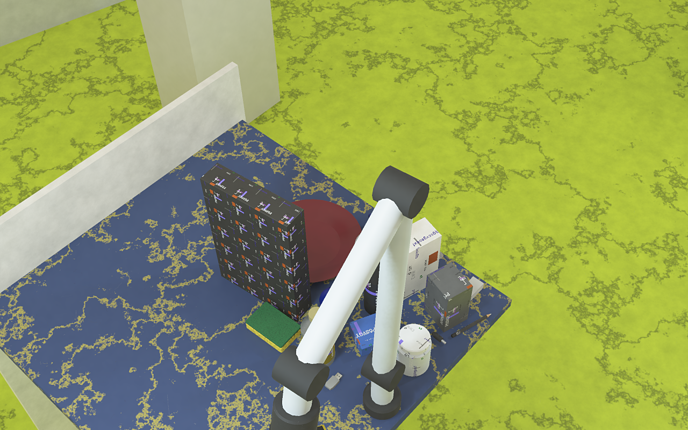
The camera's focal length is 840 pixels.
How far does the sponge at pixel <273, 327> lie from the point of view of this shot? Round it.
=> 1.8 m
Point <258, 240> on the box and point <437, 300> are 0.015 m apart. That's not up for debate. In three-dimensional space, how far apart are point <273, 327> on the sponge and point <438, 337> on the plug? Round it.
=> 0.3 m
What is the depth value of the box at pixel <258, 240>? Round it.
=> 1.7 m
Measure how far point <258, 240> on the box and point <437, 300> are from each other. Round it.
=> It looks closer to 0.4 m, so I'd double-check that 0.015 m.
